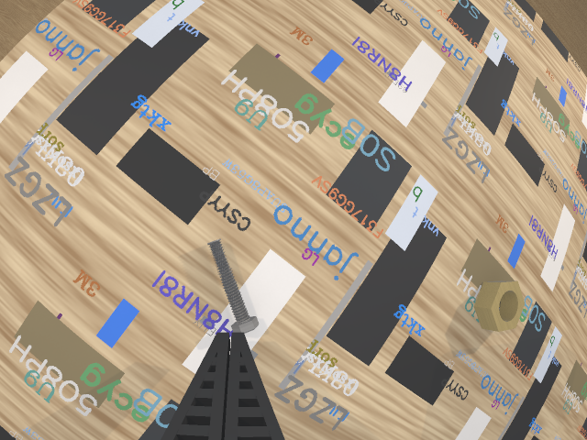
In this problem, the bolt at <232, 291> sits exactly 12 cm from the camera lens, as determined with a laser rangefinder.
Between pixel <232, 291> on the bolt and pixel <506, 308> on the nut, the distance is 13 cm.
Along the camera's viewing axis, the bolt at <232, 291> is 12 cm out.
